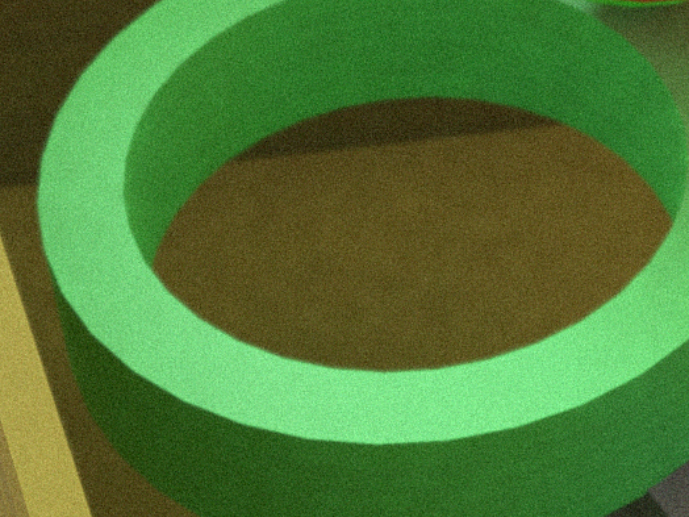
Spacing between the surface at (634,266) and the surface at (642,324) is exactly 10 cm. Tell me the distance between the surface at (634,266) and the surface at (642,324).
10 cm
